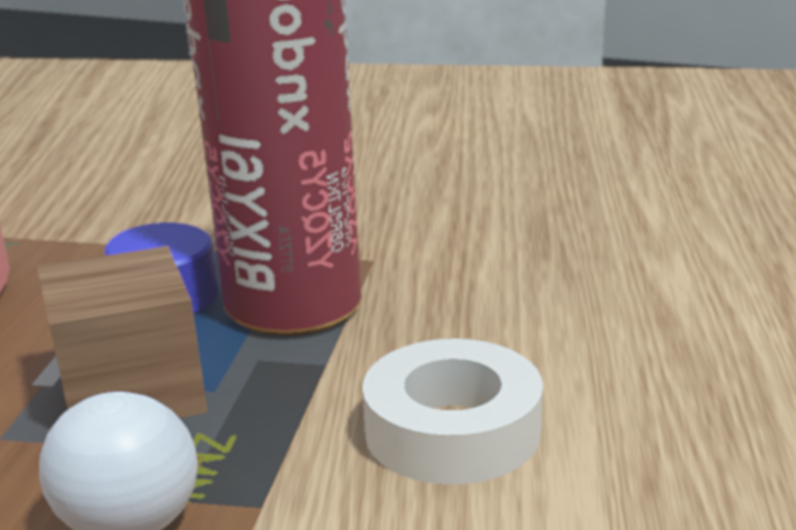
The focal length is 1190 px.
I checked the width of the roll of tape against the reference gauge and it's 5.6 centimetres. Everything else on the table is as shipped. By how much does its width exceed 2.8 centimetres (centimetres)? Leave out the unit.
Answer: 2.8
